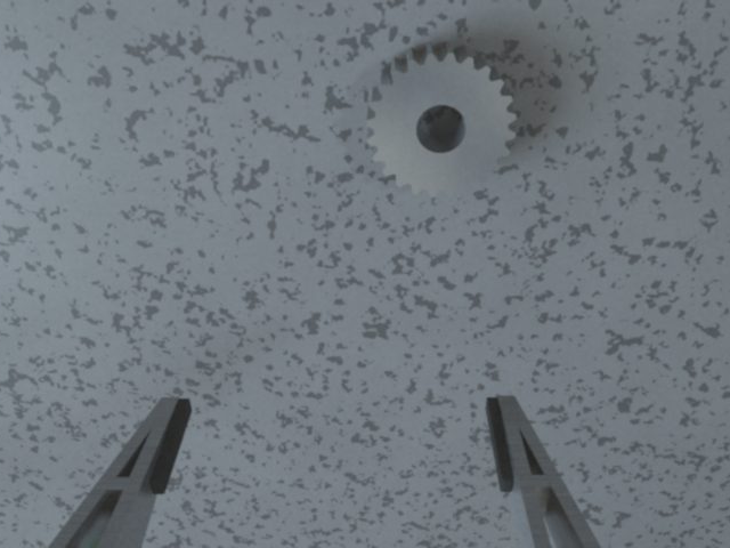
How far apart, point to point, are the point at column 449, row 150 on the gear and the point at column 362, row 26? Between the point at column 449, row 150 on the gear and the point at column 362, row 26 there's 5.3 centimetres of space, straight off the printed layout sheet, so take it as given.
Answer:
5.3 centimetres
